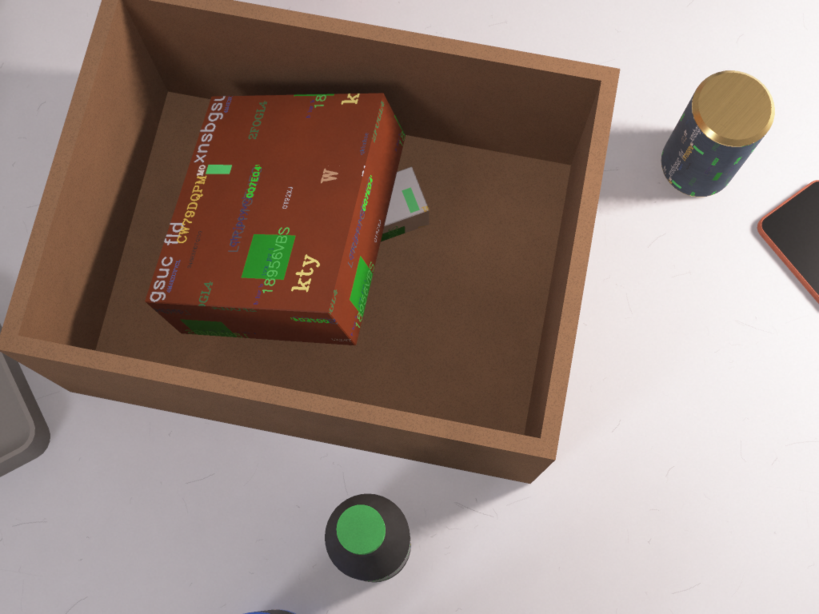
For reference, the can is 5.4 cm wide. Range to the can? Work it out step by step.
Real span ≈ 5.4 cm (your figure)
Endpoints: (685, 110), (748, 157)
Span in the image = √((748 − 685)² + (157 − 110)²) = 79 px
Focal length ≈ 1090 px
Distance = focal length × real span / span in the image = 1090 × 5.4 / 79 = 74.5 cm
